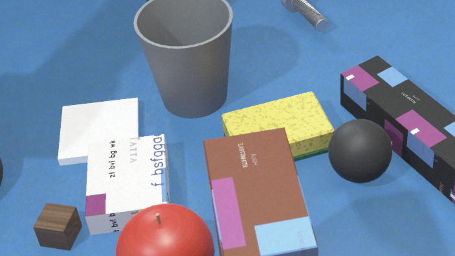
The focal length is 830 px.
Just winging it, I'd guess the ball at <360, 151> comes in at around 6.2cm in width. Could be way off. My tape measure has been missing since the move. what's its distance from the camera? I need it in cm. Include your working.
Actual span ≈ 5.5 cm
Edge pixels: (328, 151), (391, 151)
Span in the image = 391 − 328 = 63 px
Distance from the camera = focal length × actual span / span in the image = 830 × 5.5 / 63 = 72.5 cm
